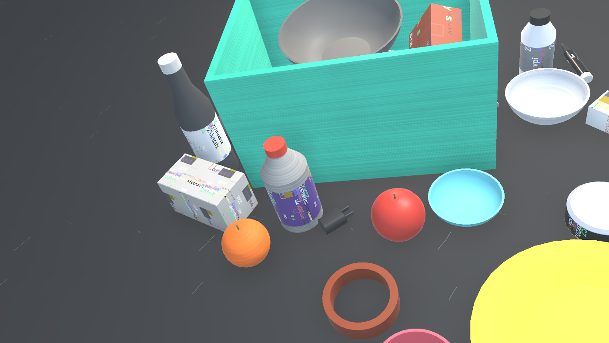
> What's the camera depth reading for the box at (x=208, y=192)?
Approx. 78.5 cm
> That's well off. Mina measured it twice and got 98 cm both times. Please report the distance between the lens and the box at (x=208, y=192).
98 cm
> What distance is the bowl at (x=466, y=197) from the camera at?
Approx. 93.8 cm
